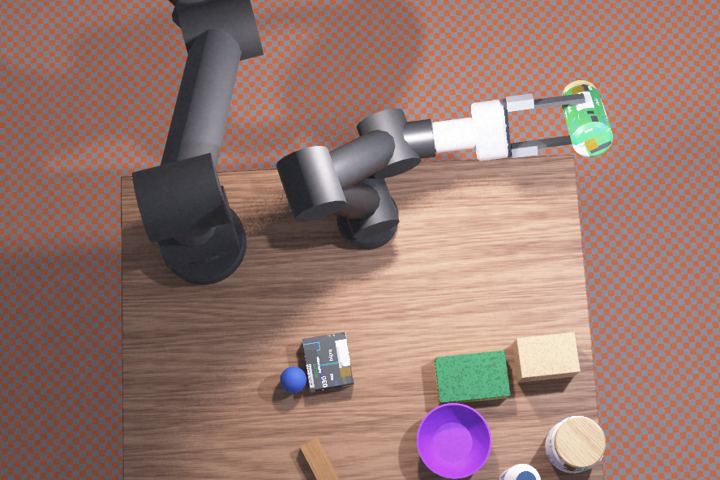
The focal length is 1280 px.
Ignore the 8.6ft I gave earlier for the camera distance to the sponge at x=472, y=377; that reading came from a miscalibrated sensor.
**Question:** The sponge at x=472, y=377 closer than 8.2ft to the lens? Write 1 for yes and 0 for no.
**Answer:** 1

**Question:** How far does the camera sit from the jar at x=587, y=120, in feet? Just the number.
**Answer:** 6.3

